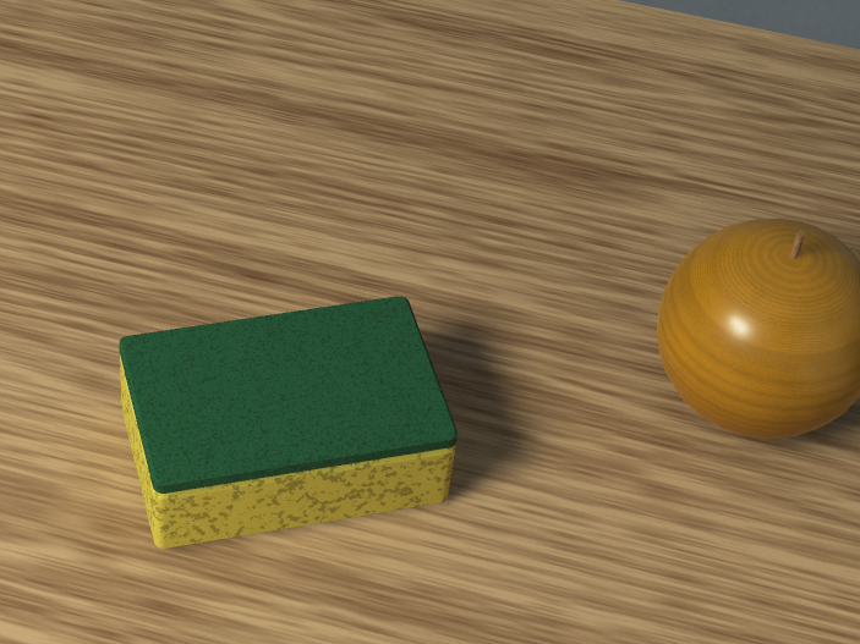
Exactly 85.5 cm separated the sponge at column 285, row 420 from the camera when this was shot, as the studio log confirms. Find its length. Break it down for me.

Distance = 85.5 cm (as stated)
Edges: (131, 444), (441, 393)
Span in the image = sqrt((441 - 131)^2 + (444 - 393)^2) = 314 px
Focal length ≈ 2040 px
Actual span = distance * span in the image / focal length = 85.5 * 314 / 2040 = 13.2 cm
